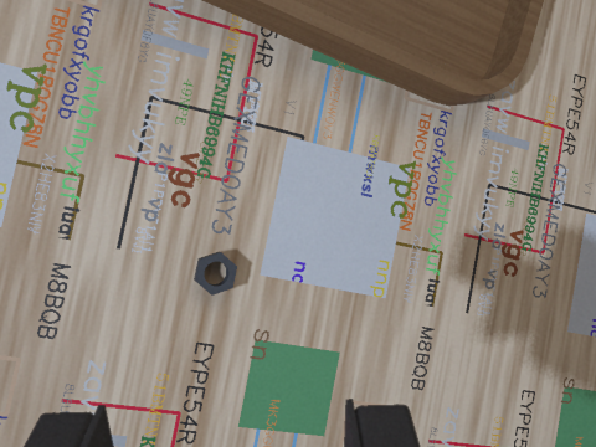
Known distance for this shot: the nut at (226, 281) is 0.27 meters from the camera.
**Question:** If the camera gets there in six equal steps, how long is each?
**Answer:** 0.045 meters

